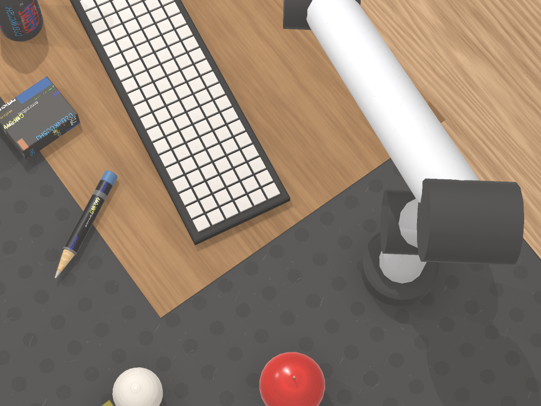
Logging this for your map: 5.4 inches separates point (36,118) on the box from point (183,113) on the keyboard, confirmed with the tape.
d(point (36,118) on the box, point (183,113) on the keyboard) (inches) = 5.4
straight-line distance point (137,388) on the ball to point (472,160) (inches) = 31
